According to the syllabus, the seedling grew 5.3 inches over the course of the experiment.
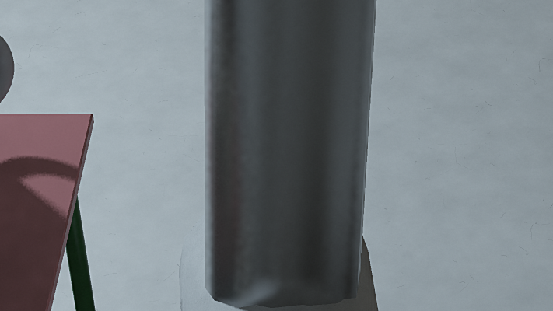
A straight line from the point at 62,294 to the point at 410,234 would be 16.9 inches long.
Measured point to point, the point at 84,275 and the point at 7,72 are 5.8 inches apart.
